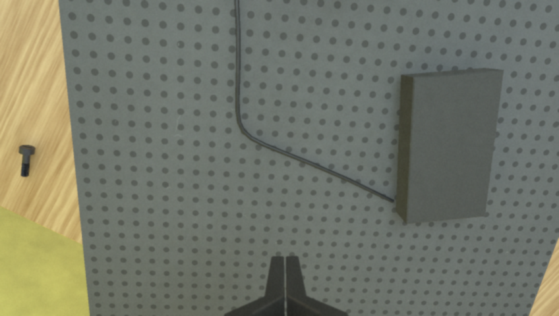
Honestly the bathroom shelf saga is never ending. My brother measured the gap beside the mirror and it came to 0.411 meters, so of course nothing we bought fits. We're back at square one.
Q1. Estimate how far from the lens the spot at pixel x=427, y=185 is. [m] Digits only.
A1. 0.254

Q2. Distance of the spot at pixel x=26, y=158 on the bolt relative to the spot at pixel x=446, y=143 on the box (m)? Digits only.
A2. 0.296

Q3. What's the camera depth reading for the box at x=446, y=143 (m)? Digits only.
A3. 0.244

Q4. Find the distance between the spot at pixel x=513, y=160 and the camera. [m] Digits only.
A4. 0.277

